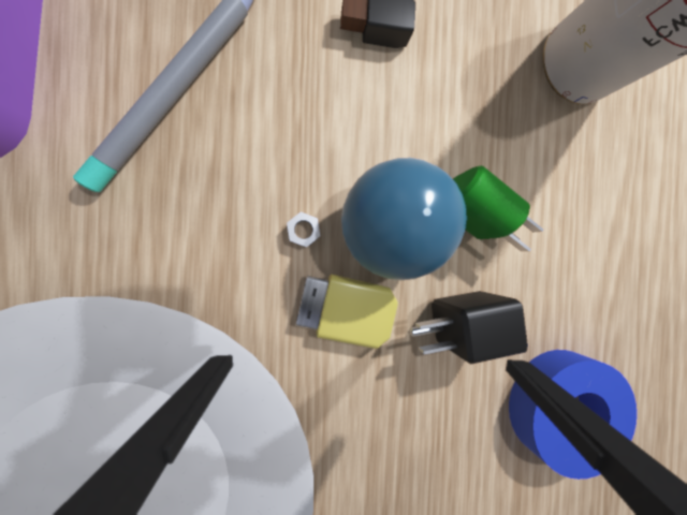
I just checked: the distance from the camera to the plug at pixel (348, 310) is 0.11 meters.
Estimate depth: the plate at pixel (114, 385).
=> approx. 0.104 meters
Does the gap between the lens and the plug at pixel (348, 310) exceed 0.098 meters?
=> yes
